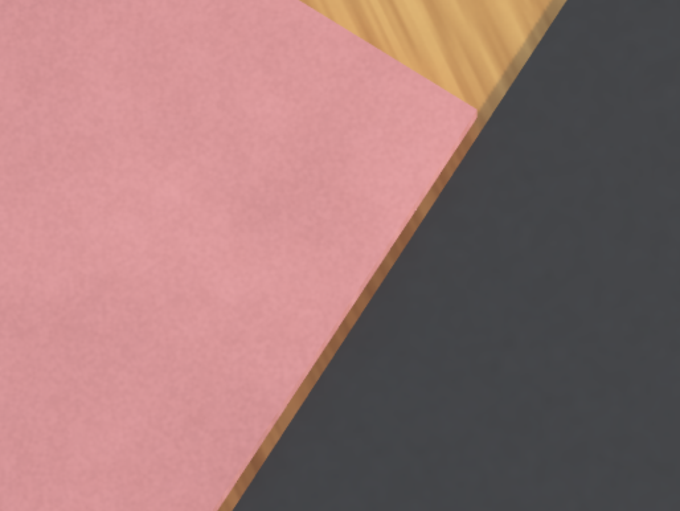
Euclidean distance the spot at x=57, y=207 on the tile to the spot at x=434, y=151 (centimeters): 5
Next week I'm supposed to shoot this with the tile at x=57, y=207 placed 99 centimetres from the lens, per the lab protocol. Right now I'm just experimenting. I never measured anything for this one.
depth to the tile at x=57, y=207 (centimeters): 67
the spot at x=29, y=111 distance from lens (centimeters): 68
